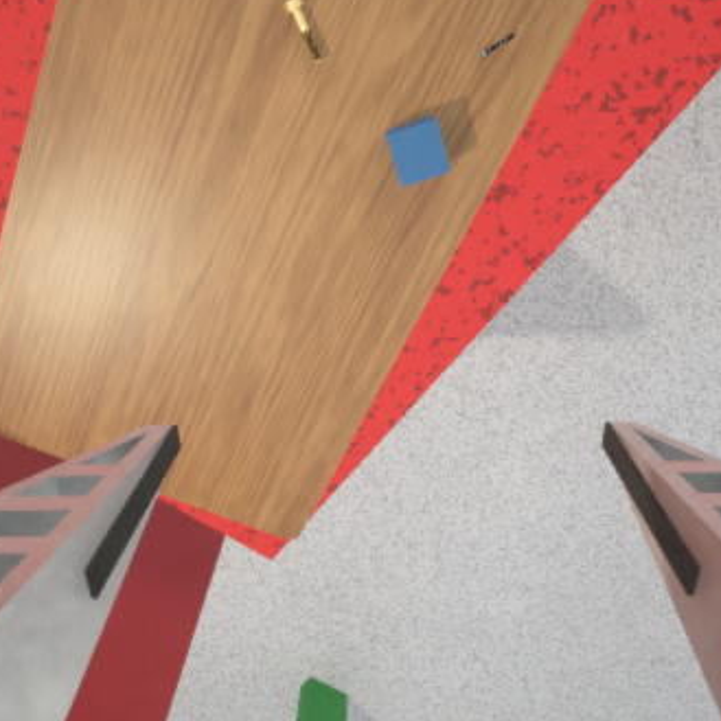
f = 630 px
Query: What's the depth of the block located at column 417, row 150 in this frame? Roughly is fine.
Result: Around 36 centimetres
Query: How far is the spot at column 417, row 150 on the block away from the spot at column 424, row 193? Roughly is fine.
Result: Around 4 centimetres
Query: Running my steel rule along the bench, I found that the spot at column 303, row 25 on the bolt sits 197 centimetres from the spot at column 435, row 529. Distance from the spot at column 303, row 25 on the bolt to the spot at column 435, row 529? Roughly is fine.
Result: 197 centimetres
